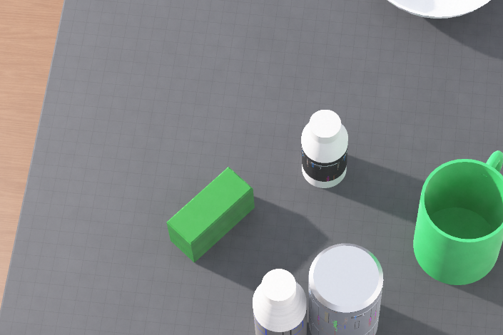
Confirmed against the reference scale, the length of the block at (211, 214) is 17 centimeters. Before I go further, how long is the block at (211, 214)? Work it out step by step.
Actual size = 17.0 cm (your figure)
There's nothing to calculate: the length is 17.0 cm.
